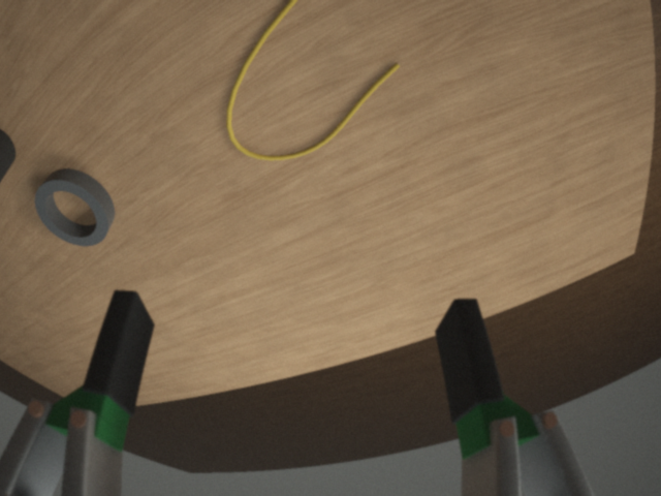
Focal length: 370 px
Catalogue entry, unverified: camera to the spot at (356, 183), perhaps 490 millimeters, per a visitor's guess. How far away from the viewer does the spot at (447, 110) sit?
~344 millimeters

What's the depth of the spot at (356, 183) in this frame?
~404 millimeters

